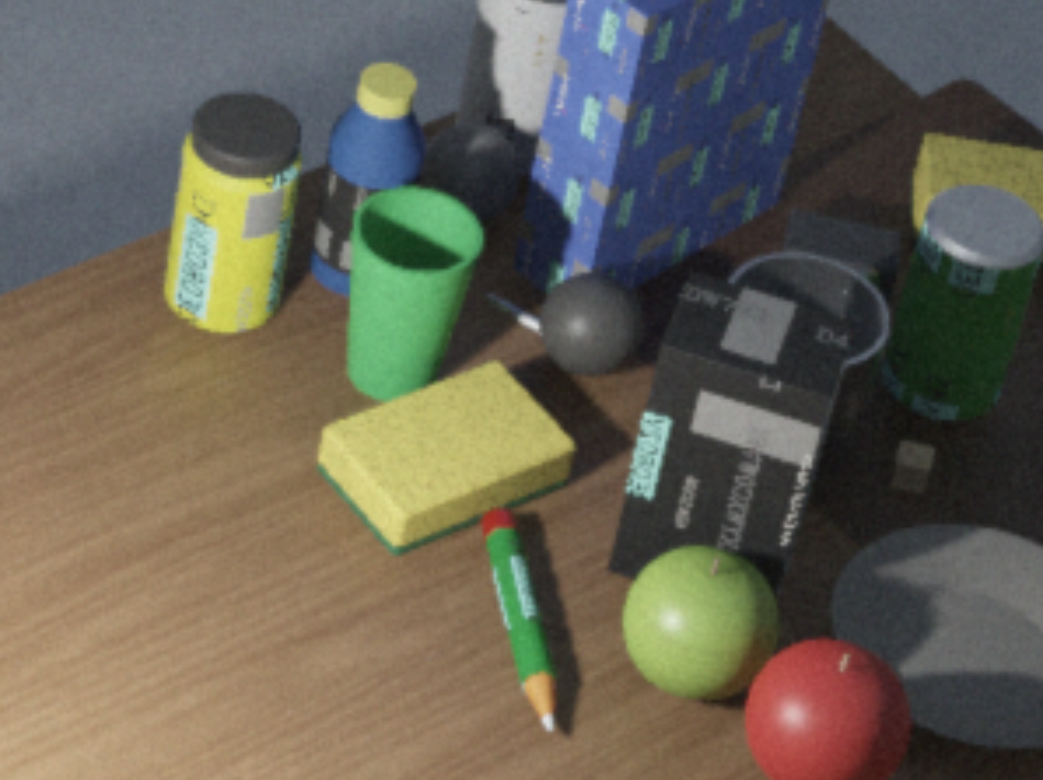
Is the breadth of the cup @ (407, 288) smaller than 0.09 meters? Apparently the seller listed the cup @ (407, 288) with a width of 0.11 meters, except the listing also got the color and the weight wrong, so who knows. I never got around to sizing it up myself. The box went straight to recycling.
yes
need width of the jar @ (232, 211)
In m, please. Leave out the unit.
0.06
